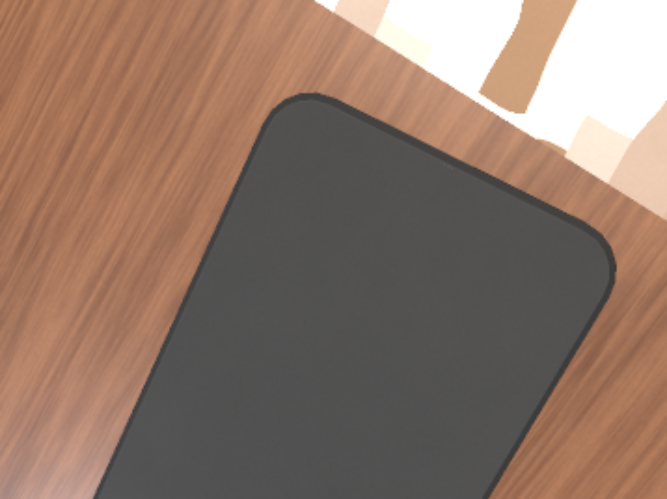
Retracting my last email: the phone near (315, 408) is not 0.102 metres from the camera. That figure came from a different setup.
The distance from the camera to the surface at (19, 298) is 0.195 metres.
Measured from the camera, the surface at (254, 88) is 0.18 metres away.
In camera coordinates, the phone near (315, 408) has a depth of 0.177 metres.
